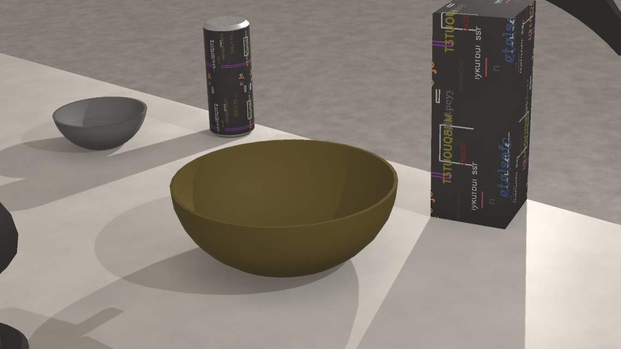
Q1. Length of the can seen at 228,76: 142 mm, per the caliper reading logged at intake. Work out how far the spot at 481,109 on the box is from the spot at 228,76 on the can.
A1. 355 mm.

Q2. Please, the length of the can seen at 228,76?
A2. 142 mm.

